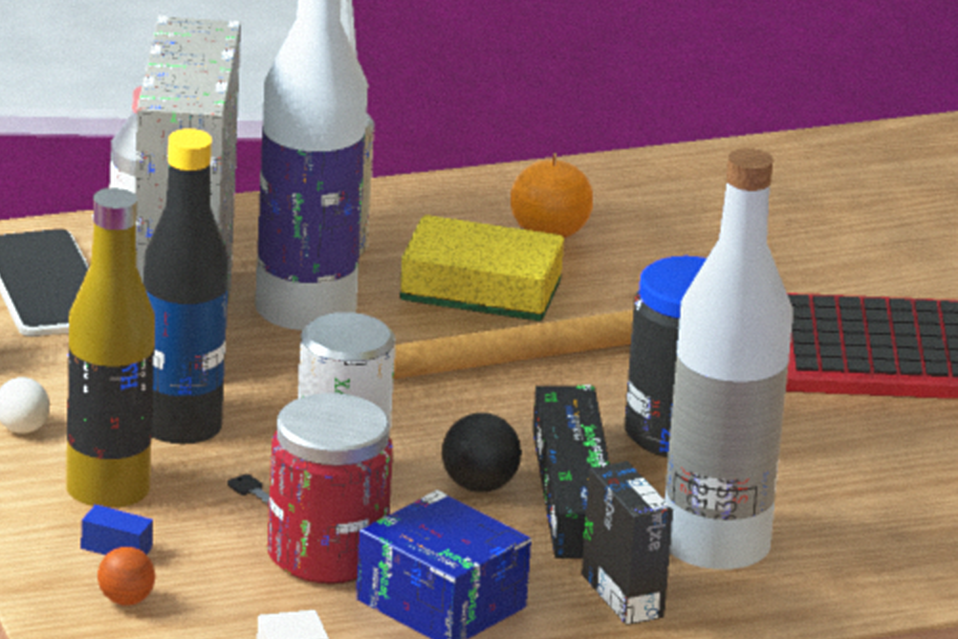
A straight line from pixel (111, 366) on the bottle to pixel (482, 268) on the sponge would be 1.4 feet long.
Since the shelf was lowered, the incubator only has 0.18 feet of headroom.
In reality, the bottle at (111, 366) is 0.2 feet wide.
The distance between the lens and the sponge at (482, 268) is 13.5 feet.
